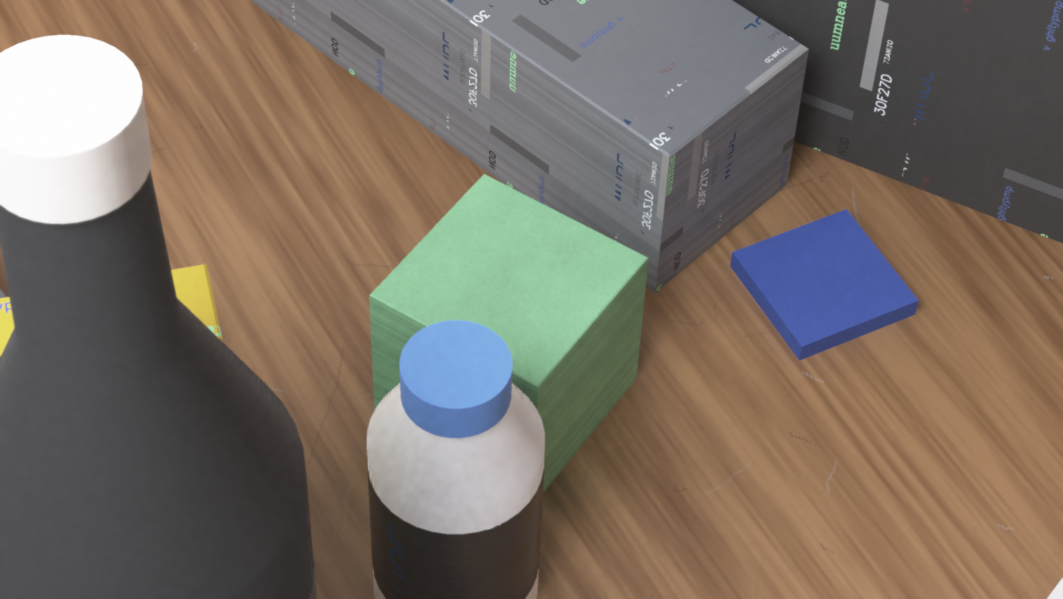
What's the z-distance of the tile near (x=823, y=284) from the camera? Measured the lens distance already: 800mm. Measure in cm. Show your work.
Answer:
Distance from the camera = 80.0 cm, as given
So the depth is 80.0 cm.
